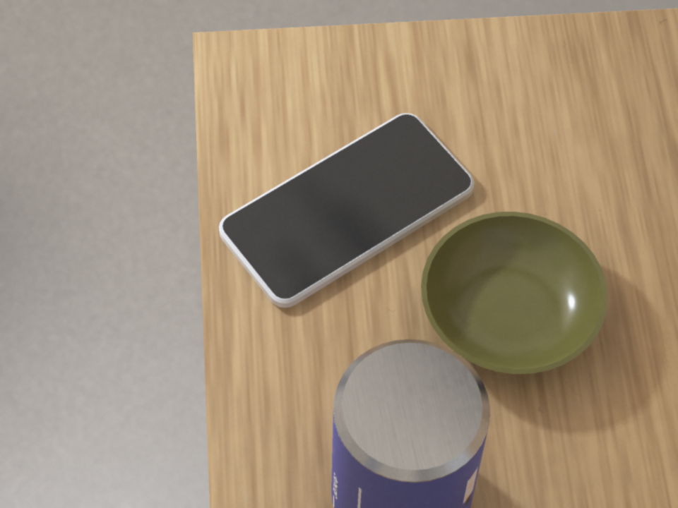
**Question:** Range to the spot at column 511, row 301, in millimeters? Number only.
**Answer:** 904

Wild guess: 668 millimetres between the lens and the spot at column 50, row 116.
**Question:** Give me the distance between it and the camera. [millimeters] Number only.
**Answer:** 2033

